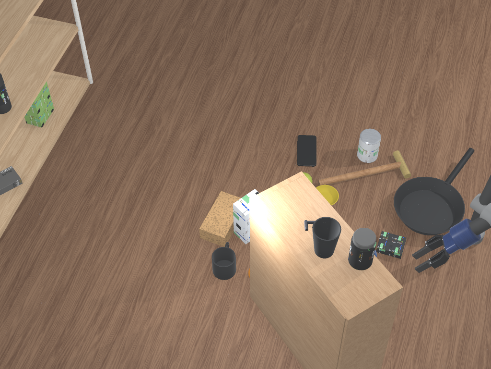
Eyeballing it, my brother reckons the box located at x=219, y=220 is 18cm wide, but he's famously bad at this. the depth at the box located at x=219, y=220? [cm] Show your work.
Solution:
Actual size ≈ 9.2 cm
Edge pixels: (208, 213), (233, 222)
Apparent size = √((233 − 208)² + (222 − 213)²) = 27 px
Focal length ≈ 850 px
Distance from the camera = focal length × actual size ÷ apparent size = 850 × 9.2 ÷ 27 = 289.6 cm
